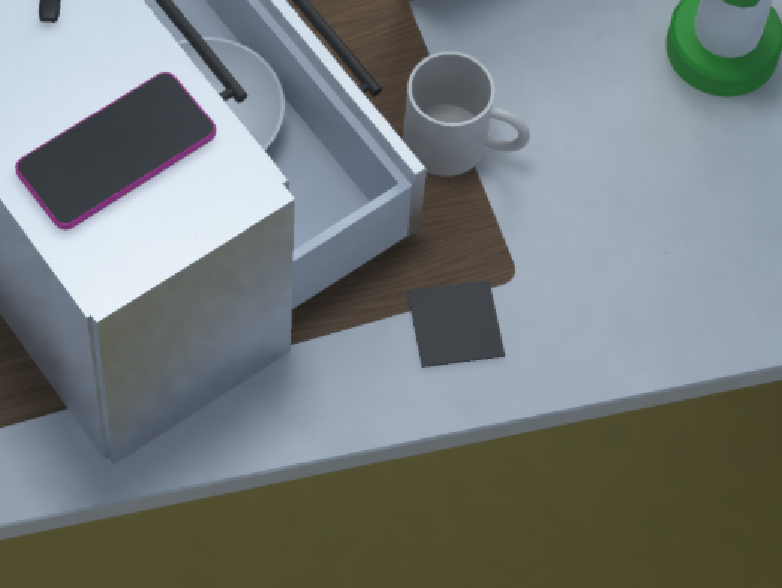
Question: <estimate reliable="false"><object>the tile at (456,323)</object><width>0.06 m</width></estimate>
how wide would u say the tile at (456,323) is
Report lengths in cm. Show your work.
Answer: Distance ≈ 218.4 cm
Endpoints: (416, 329), (496, 317)
Span in the image = √((496 − 416)² + (329 − 317)²) = 81 px
Focal length ≈ 2590 px
Actual span = distance × span in the image ÷ focal length = 218.4 × 81 ÷ 2590 = 6.8 cm
